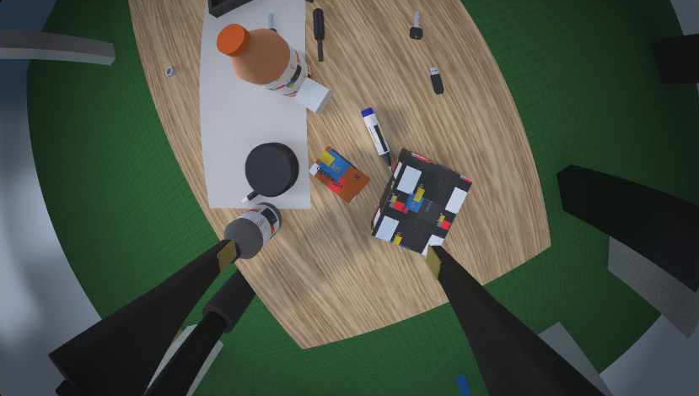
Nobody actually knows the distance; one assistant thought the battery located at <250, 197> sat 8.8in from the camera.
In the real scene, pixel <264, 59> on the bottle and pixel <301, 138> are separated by 7in, point to point.
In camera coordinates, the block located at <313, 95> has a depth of 13in.
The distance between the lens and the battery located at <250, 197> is 16.1in.
